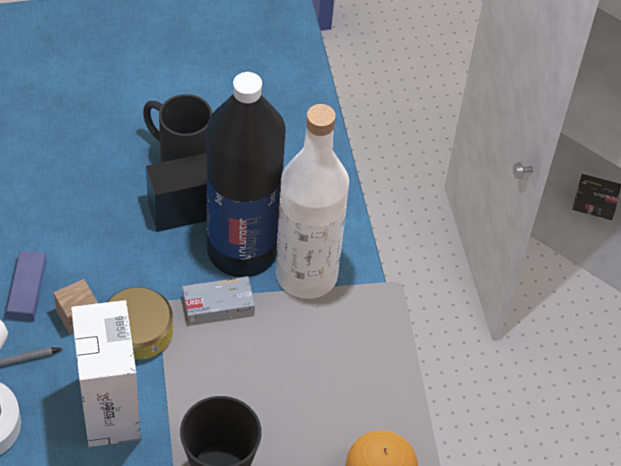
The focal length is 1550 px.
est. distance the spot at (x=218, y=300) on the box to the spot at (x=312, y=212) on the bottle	19 cm
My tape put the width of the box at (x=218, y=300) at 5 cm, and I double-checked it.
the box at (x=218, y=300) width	5 cm
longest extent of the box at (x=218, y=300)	9 cm
